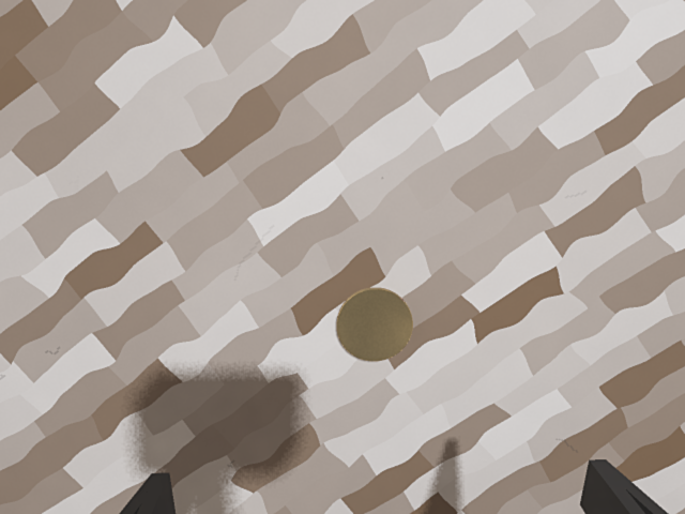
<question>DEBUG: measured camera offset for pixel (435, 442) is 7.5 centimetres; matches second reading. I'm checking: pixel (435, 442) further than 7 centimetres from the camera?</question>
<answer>yes</answer>
